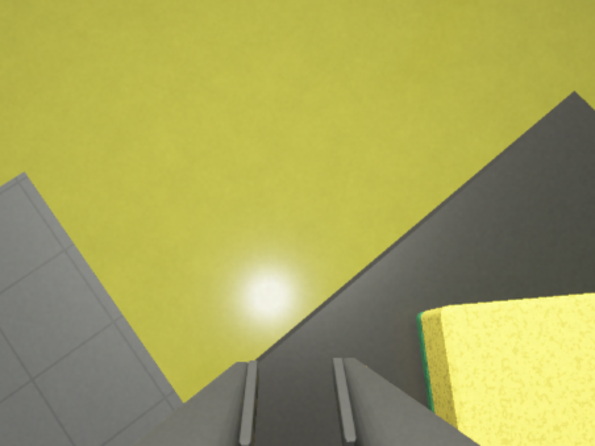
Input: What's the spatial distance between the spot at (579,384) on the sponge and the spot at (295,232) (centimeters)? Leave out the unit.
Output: 93.4
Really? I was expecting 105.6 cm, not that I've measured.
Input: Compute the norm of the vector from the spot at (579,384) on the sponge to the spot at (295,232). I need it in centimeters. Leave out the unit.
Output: 93.4
